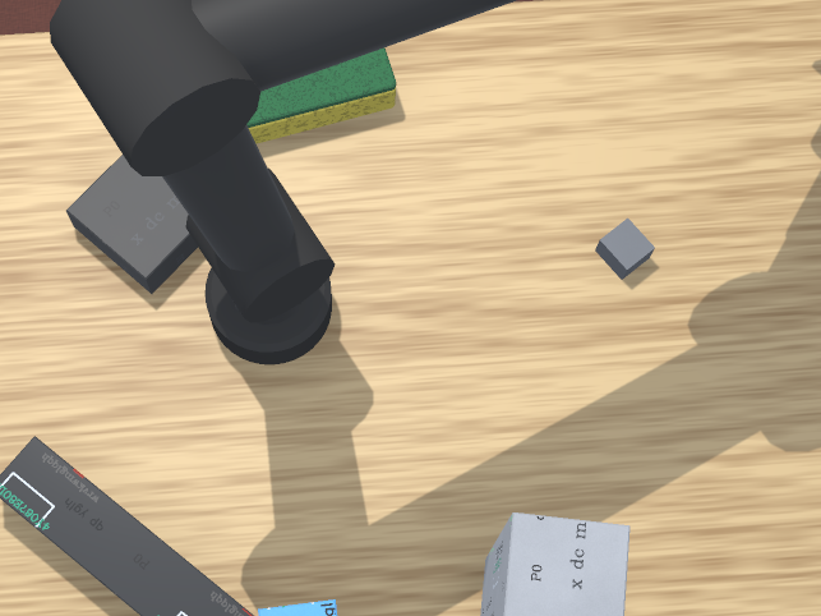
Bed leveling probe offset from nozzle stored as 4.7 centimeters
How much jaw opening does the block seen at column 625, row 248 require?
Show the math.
Distance from the camera ~ 90.1 cm
Opposite edges: (607, 264), (641, 233)
Apparent size = sqrt((641 - 607)**2 + (264 - 233)**2) = 46 px
Focal length ~ 1430 px
Actual size = distance from the camera * apparent size / focal length = 90.1 * 46 / 1430 = 2.9 cm
